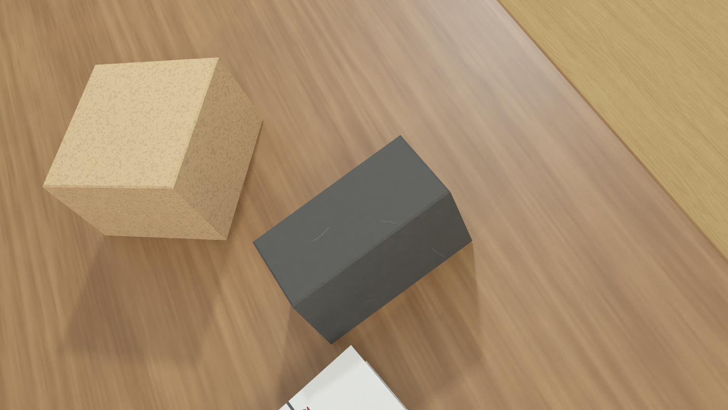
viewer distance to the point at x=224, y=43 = 44.3 cm
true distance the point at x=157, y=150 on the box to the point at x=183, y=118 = 1.9 cm
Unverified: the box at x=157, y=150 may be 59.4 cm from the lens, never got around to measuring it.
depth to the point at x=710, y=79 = 112.9 cm
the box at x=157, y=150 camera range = 34.5 cm
